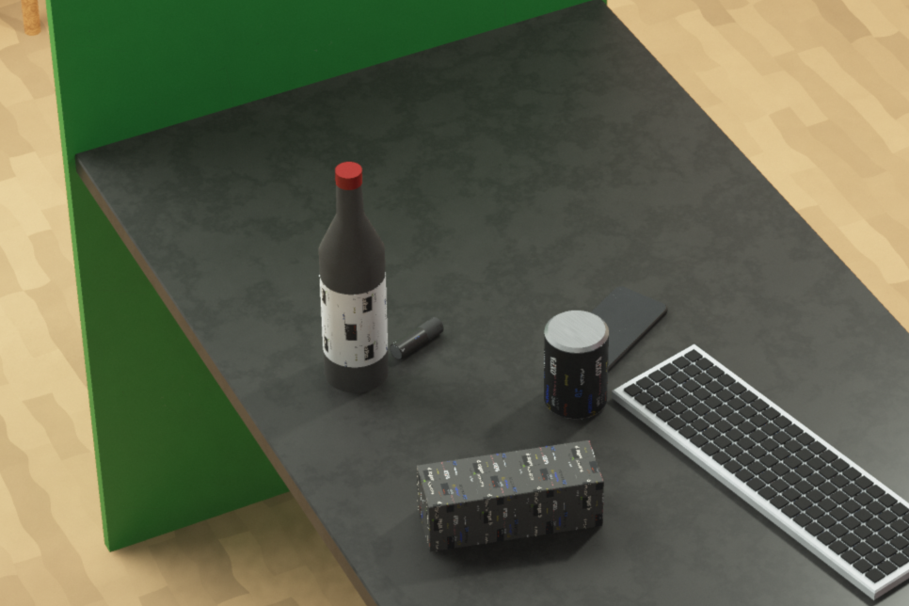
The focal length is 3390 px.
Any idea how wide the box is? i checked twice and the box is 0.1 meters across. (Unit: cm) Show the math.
Actual size = 10.0 cm, as given
No estimate is needed, so the answer is 10.0 cm.
